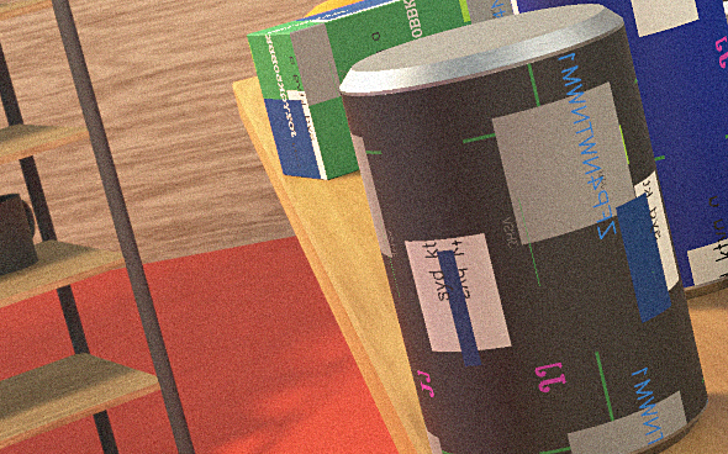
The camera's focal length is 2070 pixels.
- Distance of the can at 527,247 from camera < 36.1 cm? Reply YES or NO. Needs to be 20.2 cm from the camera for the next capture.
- NO
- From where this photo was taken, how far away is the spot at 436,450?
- roughly 53.6 cm
